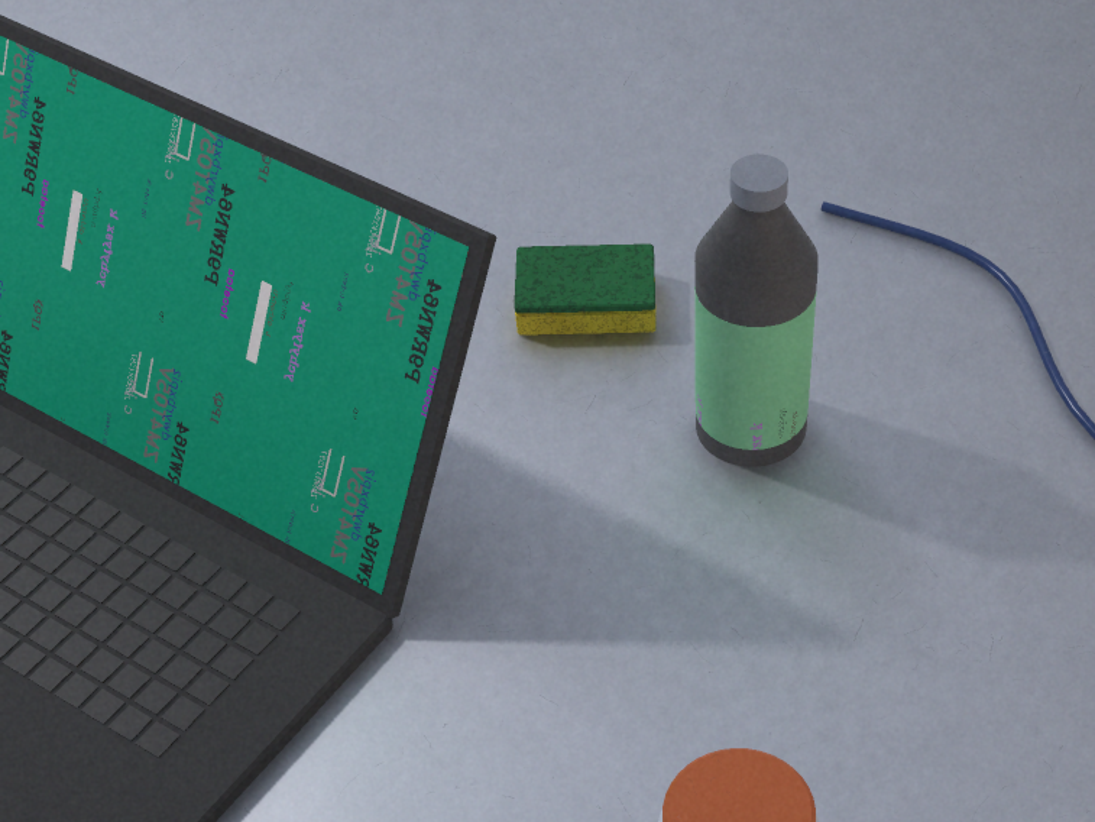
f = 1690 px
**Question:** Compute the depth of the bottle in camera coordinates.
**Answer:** 91 centimetres

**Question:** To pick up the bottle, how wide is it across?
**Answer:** 7 centimetres

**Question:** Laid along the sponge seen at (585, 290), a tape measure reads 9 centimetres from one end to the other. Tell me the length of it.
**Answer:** 9 centimetres

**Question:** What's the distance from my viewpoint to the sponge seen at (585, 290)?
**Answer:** 110 centimetres

